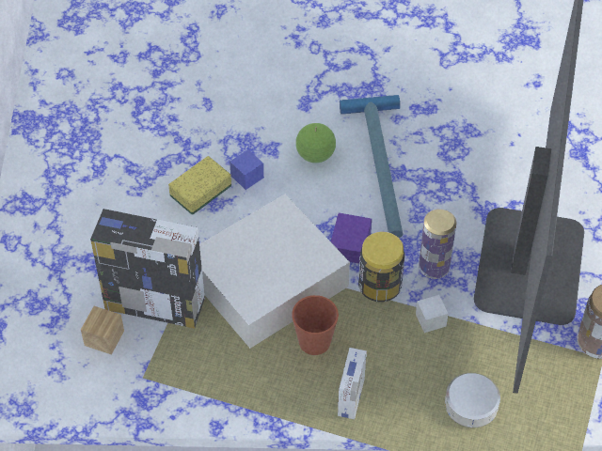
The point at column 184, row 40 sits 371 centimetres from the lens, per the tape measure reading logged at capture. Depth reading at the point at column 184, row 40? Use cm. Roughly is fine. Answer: 371 centimetres
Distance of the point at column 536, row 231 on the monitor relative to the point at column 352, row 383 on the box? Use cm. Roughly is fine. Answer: 54 centimetres
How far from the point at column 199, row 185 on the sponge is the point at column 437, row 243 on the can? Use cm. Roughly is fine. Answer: 61 centimetres
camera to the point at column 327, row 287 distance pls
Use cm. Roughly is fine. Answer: 317 centimetres
